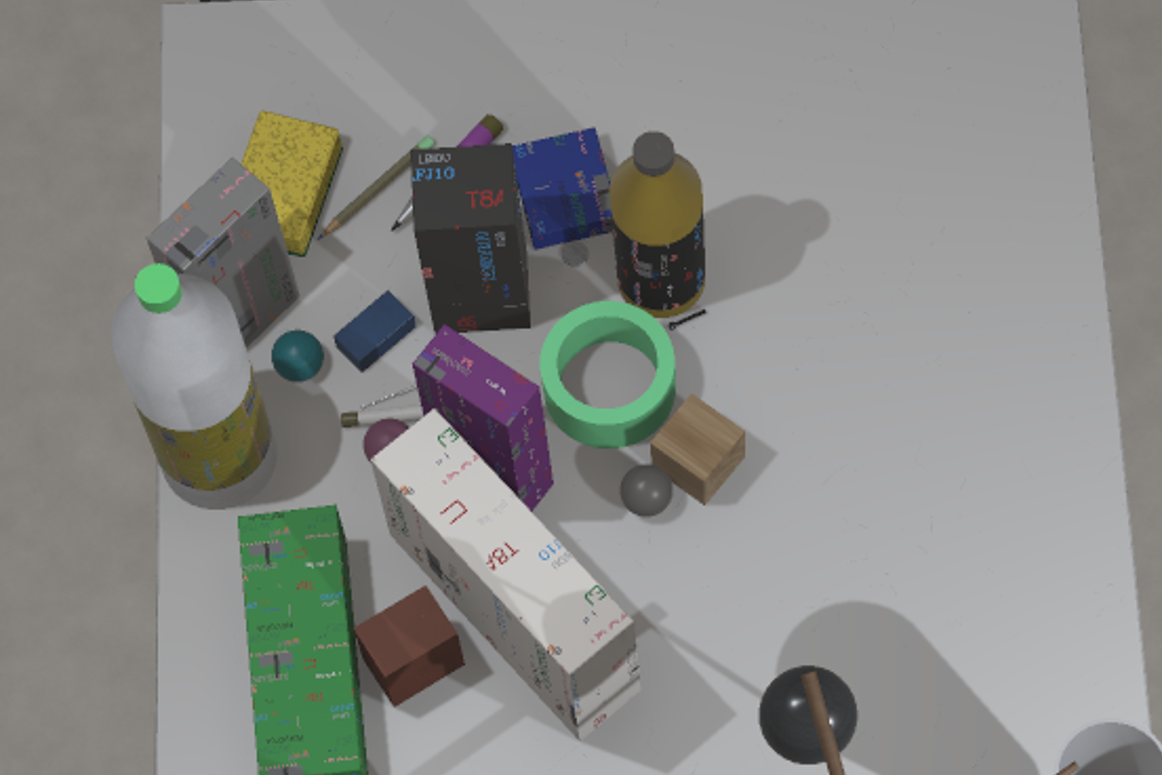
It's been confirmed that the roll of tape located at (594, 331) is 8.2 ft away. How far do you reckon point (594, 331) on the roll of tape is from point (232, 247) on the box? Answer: 0.8 ft
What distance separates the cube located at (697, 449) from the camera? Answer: 8 ft
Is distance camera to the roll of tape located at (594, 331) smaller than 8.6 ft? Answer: Yes
